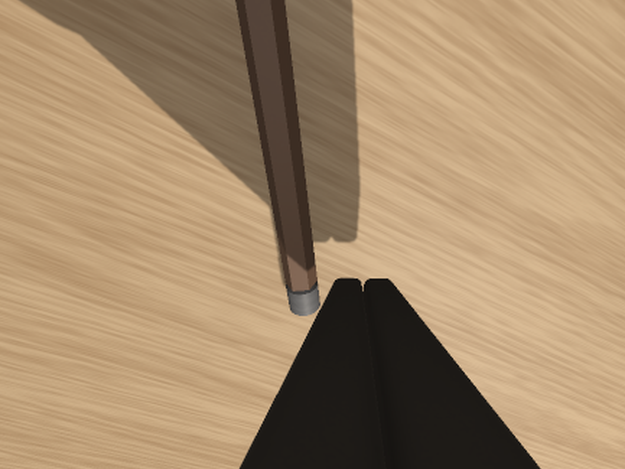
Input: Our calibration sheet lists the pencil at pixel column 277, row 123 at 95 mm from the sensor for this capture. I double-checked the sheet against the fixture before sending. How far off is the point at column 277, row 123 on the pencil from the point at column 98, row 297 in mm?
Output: 94 mm.
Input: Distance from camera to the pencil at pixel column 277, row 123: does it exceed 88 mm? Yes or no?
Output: Yes.
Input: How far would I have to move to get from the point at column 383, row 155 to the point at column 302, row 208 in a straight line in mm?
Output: 28 mm.
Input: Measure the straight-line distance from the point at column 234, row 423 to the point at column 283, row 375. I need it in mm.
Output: 42 mm.
